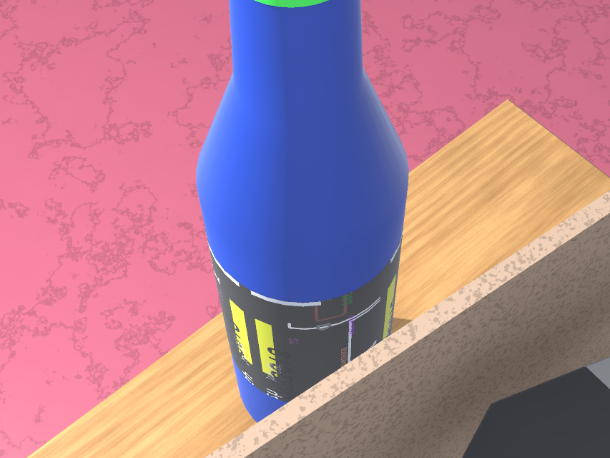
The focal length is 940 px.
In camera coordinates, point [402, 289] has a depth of 40 cm.
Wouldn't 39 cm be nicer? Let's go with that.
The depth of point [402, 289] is 40 cm.
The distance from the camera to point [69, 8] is 183.7 cm.
